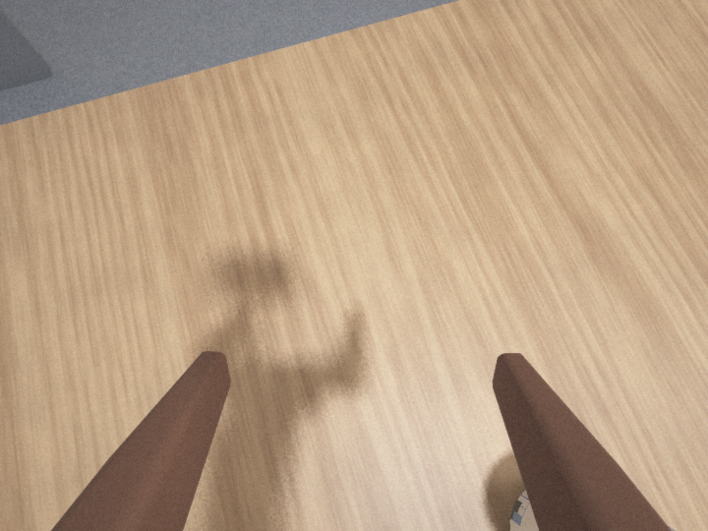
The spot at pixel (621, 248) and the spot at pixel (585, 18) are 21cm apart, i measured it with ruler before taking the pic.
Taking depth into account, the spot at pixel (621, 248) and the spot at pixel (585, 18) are 21cm apart.
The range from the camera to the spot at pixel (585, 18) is 36cm.
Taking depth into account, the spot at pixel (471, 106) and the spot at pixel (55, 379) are 35.7cm apart.
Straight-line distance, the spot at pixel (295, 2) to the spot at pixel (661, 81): 92.5cm.
